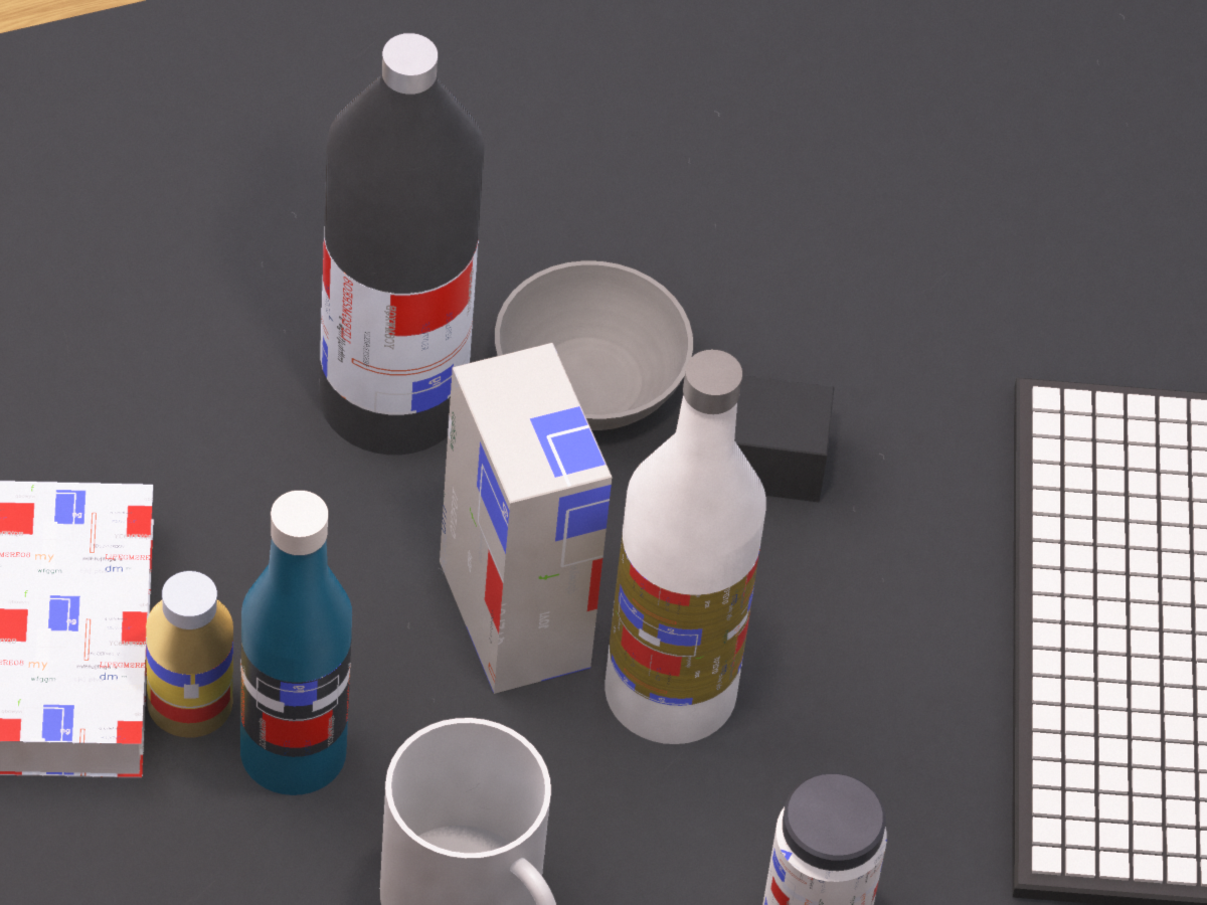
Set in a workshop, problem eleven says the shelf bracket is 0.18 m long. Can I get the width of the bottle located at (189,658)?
roughly 0.05 m
